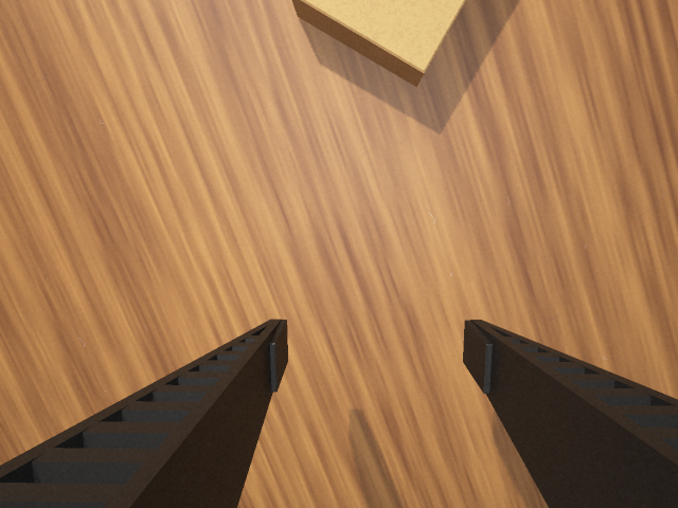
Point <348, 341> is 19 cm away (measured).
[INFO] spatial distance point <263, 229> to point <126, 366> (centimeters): 10
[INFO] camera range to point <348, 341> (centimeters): 19
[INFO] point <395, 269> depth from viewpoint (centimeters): 18.3
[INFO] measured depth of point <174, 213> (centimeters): 18.4
